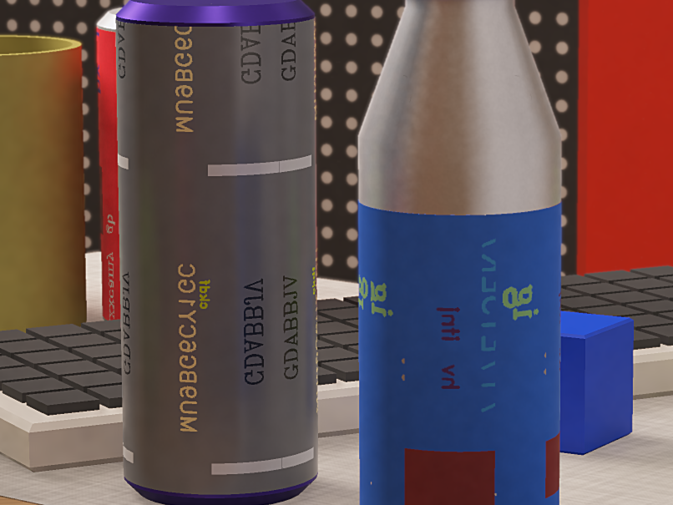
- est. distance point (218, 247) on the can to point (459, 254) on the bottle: 106 millimetres.
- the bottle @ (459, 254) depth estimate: 727 millimetres.
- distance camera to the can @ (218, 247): 815 millimetres.
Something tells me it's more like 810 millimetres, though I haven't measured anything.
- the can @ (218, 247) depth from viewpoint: 815 millimetres.
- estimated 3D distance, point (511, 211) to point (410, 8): 54 millimetres.
